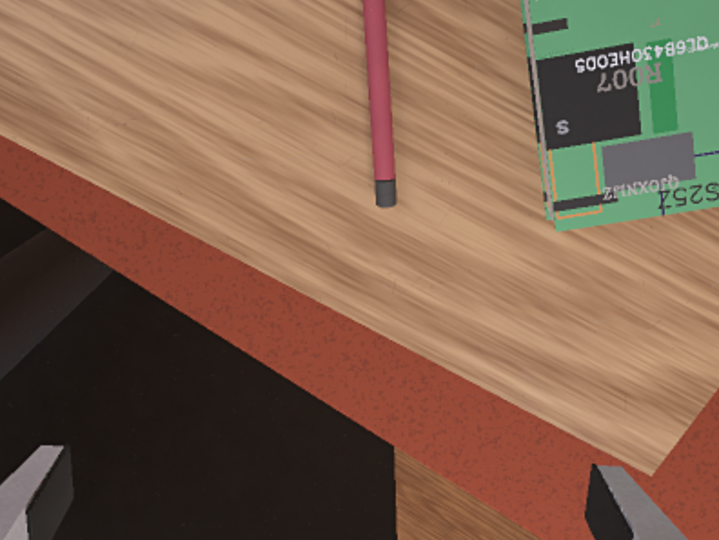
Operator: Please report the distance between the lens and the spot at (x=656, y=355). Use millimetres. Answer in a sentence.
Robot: The camera sees the spot at (x=656, y=355) at a depth of 388 millimeters.
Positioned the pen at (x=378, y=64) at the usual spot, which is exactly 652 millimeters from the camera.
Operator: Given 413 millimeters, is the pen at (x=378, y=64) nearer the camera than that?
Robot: no
